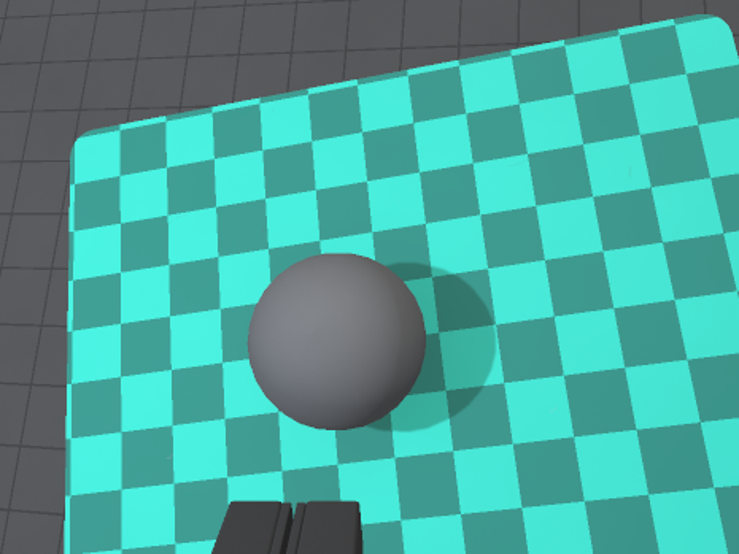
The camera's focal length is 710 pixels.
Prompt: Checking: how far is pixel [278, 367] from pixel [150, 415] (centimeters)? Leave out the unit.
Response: 10.4

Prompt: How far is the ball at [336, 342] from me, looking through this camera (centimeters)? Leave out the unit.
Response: 24

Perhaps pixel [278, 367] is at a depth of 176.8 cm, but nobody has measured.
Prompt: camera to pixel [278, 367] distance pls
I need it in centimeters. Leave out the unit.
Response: 24.6

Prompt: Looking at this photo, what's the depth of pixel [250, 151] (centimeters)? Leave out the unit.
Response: 33.7

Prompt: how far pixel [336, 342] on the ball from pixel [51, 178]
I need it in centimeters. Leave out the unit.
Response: 20.1

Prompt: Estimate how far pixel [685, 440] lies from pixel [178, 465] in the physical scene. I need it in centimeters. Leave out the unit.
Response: 20.8

